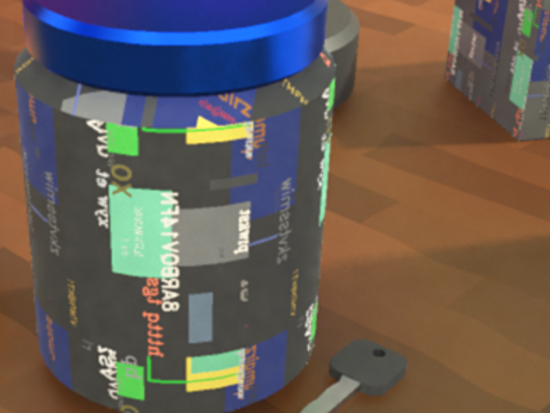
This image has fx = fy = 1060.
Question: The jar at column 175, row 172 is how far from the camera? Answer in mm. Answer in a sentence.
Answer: I'd say 240mm.

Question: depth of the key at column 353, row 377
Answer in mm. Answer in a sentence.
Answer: It's about 297mm away.

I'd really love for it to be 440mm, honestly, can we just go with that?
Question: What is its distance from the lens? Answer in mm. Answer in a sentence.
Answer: The camera is 297mm from the key at column 353, row 377.

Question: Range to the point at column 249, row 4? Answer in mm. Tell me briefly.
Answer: About 248mm.

